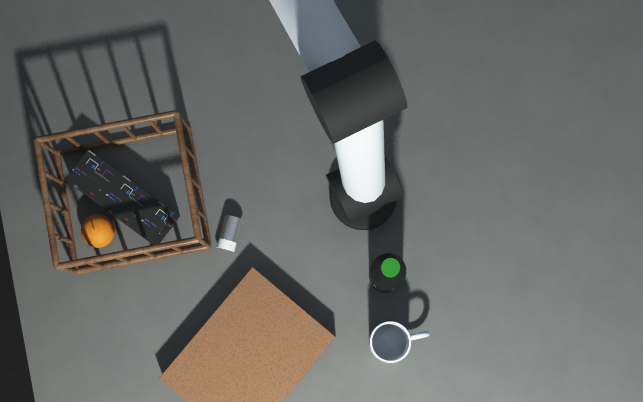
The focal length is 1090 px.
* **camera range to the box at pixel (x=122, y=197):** 6.3 ft
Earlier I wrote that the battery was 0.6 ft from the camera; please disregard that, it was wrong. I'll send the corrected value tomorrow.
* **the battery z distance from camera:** 6.4 ft
